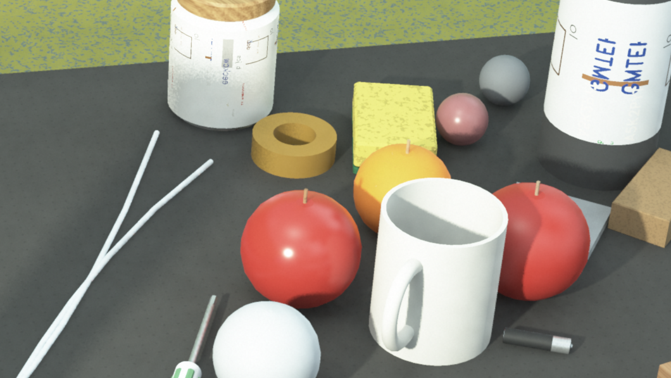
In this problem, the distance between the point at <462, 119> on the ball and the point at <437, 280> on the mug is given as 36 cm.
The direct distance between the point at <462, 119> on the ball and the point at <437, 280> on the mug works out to 36 cm.
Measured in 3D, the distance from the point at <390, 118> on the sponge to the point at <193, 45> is 21 cm.
